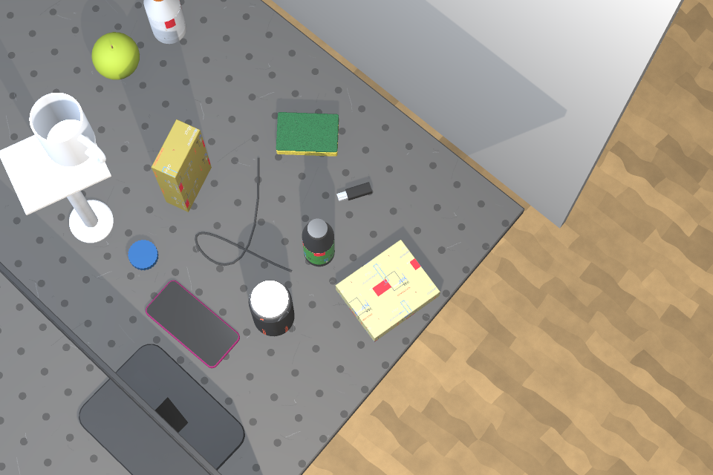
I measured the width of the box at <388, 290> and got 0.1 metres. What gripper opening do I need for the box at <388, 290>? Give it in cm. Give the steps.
True span ≈ 10.0 cm (from the question)
No estimate is needed, so the answer is 10.0 cm.
